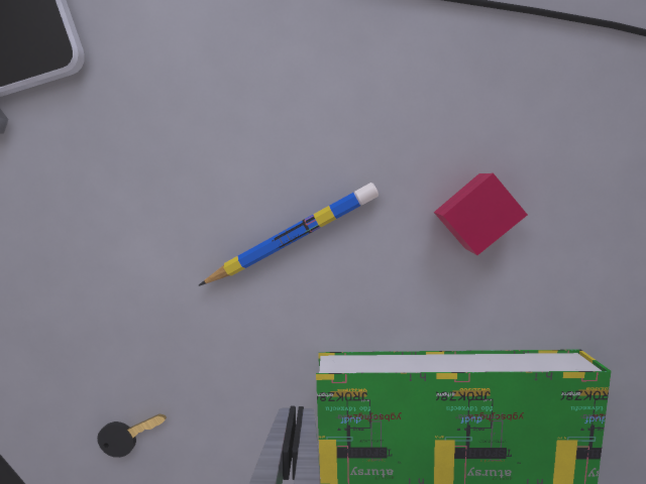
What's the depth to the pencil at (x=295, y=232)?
21 cm.

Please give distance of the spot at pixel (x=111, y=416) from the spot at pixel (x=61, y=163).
17.5 cm.

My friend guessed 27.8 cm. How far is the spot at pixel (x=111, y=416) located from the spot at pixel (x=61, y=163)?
17.5 cm.

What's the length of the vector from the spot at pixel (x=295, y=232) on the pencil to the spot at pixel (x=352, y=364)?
9 cm.

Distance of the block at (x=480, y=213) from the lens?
19.3 cm.

